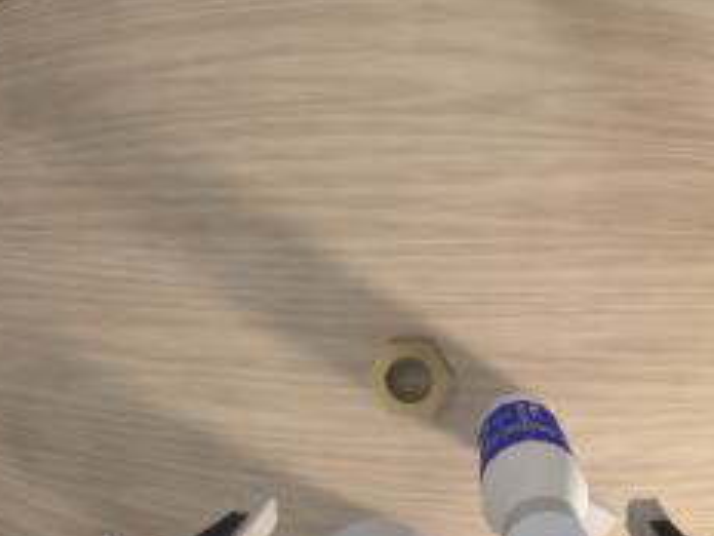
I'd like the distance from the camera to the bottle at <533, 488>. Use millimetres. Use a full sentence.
The scene depth at the bottle at <533, 488> is 189 mm.
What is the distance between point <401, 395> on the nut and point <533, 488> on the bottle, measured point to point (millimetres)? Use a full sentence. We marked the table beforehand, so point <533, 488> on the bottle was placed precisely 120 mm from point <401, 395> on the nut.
The 3D distance between point <401, 395> on the nut and point <533, 488> on the bottle comes to 120 mm.
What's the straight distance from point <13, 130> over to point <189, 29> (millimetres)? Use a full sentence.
In the real scene, point <13, 130> and point <189, 29> are separated by 161 mm, point to point.
